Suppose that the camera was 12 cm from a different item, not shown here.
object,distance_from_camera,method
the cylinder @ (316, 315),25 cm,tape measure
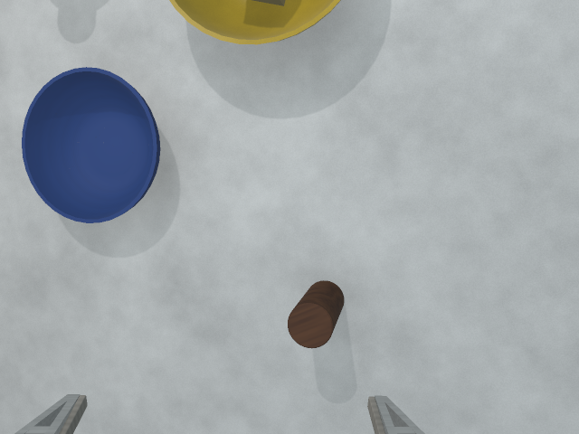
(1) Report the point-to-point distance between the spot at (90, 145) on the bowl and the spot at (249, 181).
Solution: 12.4 cm
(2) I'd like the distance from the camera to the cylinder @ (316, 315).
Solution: 25 cm
